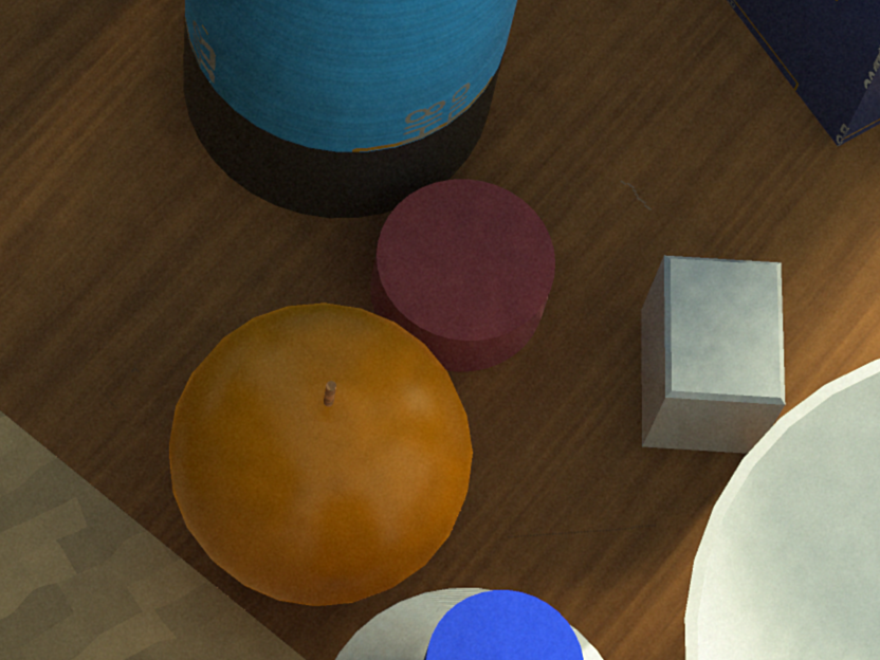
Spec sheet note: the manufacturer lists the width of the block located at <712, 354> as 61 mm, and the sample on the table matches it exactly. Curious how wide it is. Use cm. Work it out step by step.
Physical size = 6.1 cm (as stated)
No estimate is needed, so the answer is 6.1 cm.
